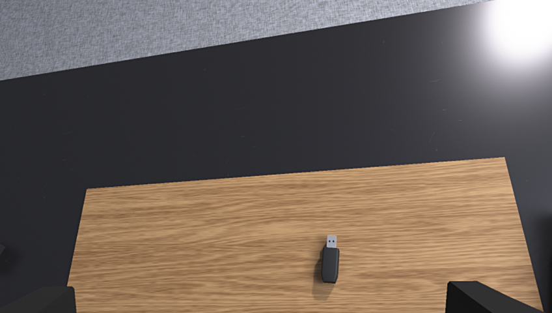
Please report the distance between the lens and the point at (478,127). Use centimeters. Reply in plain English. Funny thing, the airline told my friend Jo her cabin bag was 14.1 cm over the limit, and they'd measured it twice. The camera depth at the point at (478,127) is 45.2 cm.
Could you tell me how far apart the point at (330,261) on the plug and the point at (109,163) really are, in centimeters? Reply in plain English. The Euclidean distance from the point at (330,261) on the plug to the point at (109,163) measures 27.2 cm.
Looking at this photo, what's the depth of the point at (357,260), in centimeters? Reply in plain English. The point at (357,260) has a depth from the camera of 41.3 cm.
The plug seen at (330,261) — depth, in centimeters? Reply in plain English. In camera coordinates, the plug seen at (330,261) has a depth of 40.5 cm.
